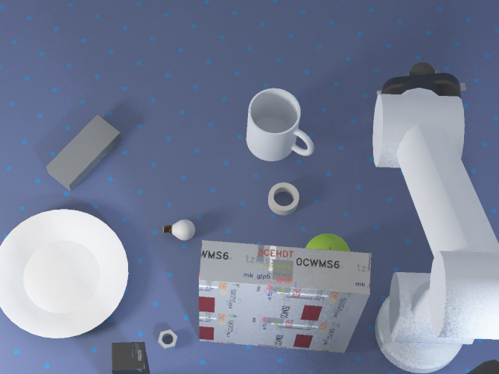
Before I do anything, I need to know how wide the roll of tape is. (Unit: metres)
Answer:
0.05m
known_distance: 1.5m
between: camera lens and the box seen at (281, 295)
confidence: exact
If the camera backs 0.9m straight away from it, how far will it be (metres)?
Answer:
2.4m
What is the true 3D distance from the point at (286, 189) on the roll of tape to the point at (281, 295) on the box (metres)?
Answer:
0.35m
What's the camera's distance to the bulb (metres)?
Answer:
1.77m
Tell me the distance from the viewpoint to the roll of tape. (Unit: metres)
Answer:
1.82m
